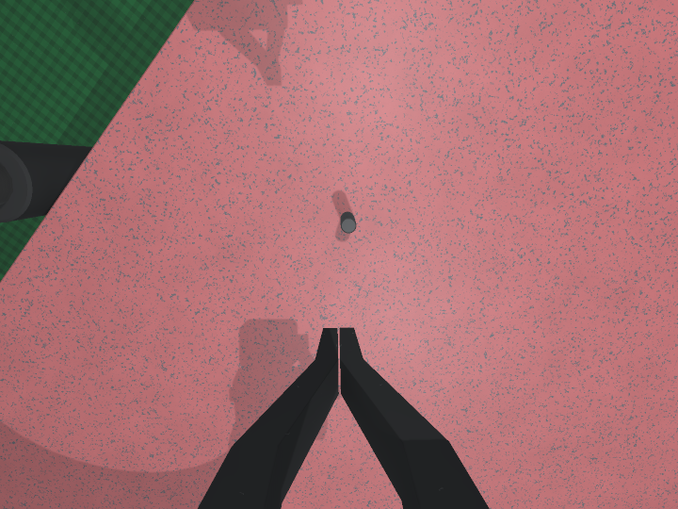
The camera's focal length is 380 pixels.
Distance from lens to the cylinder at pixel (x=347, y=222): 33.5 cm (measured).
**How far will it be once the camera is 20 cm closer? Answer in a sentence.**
It works out to 13.5 cm.

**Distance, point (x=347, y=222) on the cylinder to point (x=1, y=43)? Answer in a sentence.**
The direct distance between point (x=347, y=222) on the cylinder and point (x=1, y=43) works out to 133 cm.

